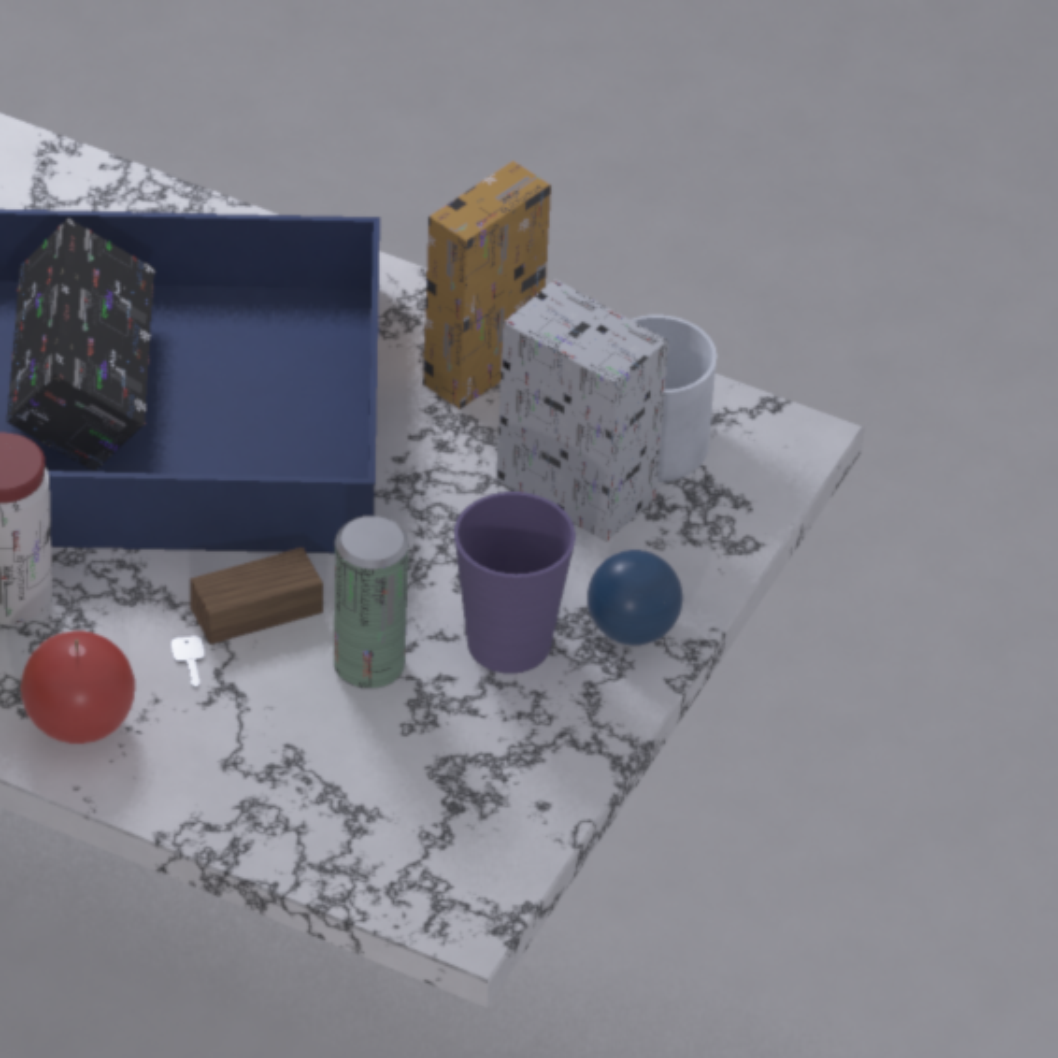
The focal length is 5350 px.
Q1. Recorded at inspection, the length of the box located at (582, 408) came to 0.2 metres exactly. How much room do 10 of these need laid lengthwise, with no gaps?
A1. 2 metres

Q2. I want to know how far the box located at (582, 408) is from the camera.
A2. 4.55 metres

